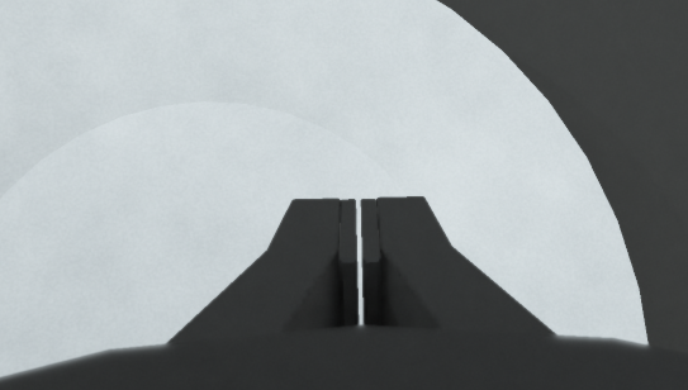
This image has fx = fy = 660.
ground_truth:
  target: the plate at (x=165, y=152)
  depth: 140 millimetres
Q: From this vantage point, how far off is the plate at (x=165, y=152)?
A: 140 millimetres.
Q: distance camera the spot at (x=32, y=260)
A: About 129 millimetres.
